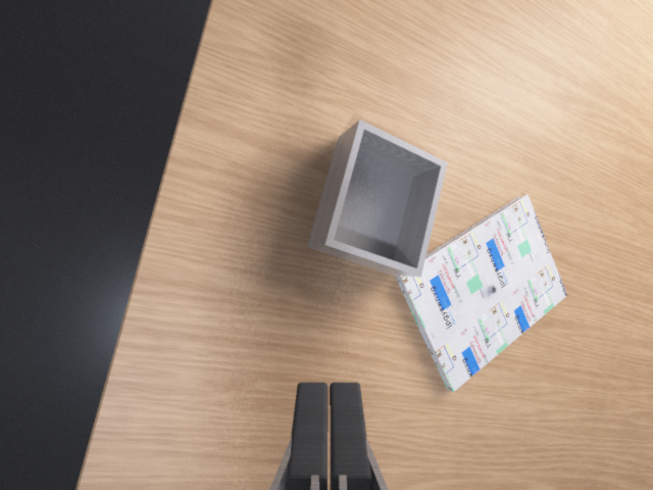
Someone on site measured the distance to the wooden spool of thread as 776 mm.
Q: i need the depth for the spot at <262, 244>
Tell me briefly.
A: 355 mm, roughly.
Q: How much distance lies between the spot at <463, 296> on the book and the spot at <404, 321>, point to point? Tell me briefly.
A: 84 mm
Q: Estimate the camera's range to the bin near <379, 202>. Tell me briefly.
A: Maybe 404 mm.
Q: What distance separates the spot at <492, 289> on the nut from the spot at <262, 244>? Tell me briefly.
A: I get 299 mm.
